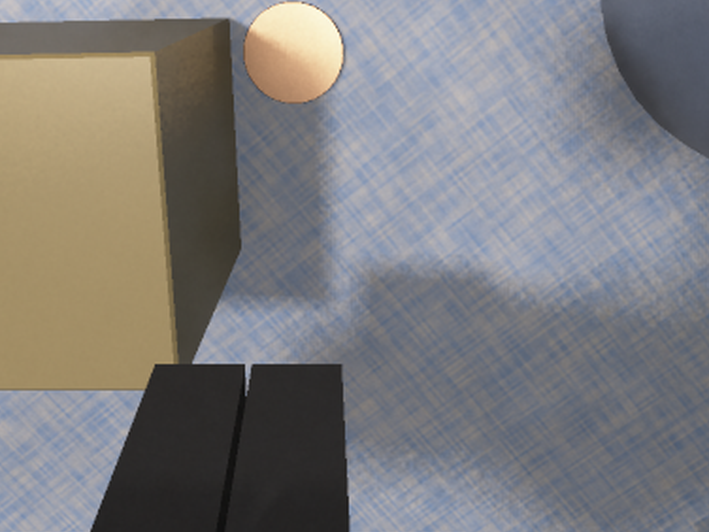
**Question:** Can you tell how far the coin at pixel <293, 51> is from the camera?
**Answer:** The camera sees the coin at pixel <293, 51> at a depth of 208 millimetres.

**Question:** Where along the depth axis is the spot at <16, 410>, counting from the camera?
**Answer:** Seen from the camera, the spot at <16, 410> lies at a depth of 240 millimetres.

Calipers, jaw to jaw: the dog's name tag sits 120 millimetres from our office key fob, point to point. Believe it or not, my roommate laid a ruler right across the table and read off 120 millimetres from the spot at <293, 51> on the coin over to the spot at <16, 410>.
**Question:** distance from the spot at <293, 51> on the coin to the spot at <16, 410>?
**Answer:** The distance from the spot at <293, 51> on the coin to the spot at <16, 410> is 120 millimetres.

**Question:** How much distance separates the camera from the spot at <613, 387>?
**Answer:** Seen from the camera, the spot at <613, 387> lies at a depth of 239 millimetres.

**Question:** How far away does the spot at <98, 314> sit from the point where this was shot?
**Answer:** Along the camera's viewing axis, the spot at <98, 314> is 150 millimetres out.

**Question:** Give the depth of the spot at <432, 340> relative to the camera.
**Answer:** The spot at <432, 340> sits 236 millimetres from the camera.

